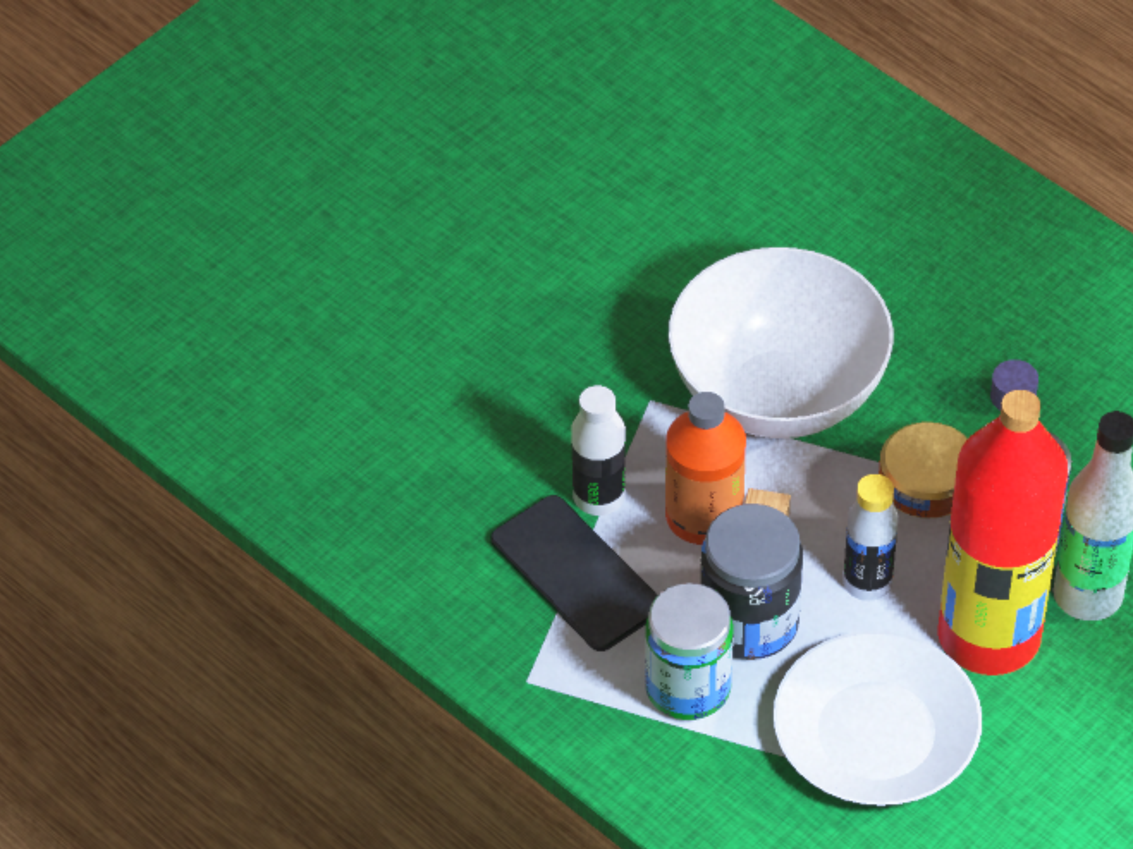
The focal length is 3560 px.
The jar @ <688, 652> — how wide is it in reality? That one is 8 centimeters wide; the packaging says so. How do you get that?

True size ≈ 8.0 cm (your figure)
So the width is 8.0 cm.
